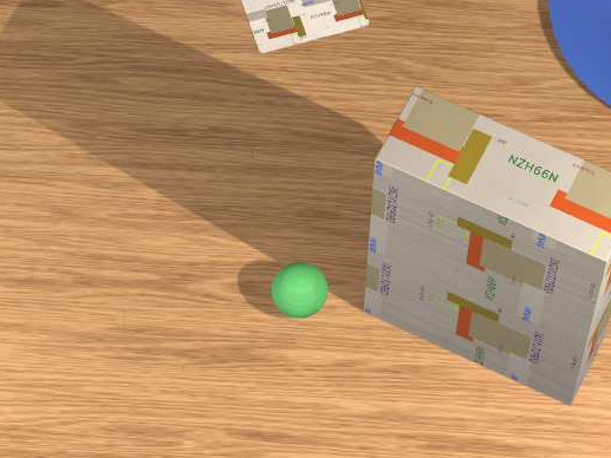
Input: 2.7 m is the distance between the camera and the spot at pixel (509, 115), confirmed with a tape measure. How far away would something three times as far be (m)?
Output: 8.1
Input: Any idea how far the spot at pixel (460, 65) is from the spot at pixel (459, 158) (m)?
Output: 0.4
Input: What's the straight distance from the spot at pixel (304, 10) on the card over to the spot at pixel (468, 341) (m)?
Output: 0.4
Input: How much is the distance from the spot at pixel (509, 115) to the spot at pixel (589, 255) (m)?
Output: 0.4
